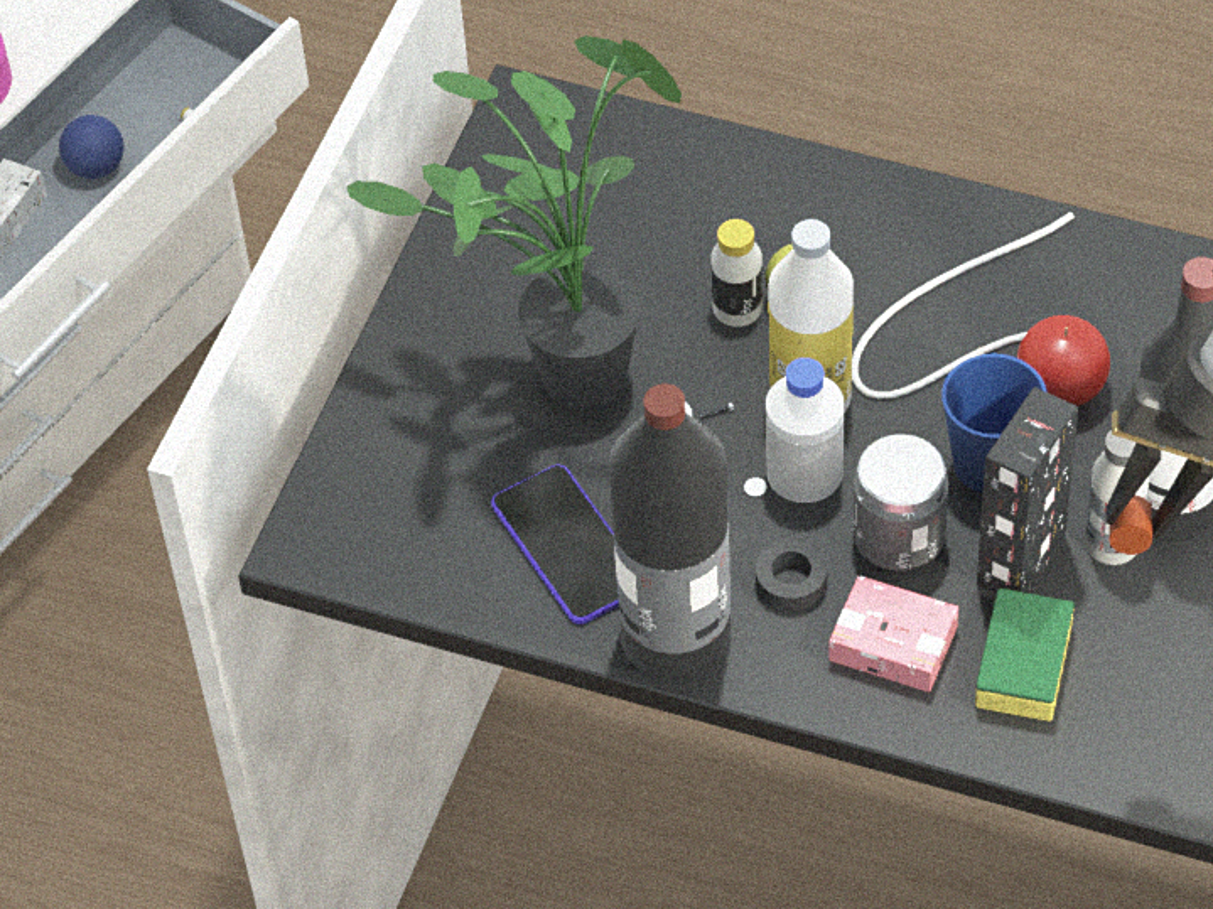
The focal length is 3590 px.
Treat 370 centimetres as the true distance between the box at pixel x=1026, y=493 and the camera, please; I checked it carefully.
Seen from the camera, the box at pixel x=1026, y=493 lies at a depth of 370 centimetres.
